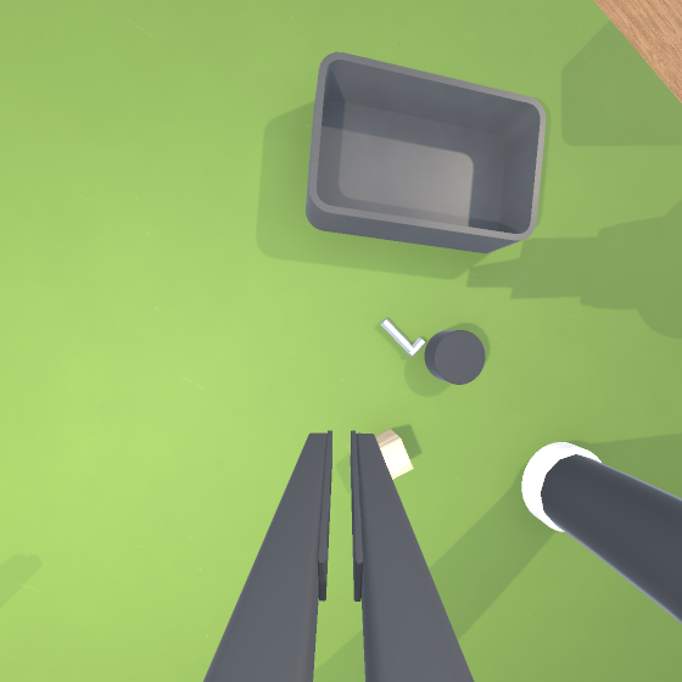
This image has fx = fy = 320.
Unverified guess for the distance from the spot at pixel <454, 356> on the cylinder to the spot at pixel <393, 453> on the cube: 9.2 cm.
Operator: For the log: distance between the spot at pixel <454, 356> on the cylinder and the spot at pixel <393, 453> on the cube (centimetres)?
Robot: About 10.6 cm
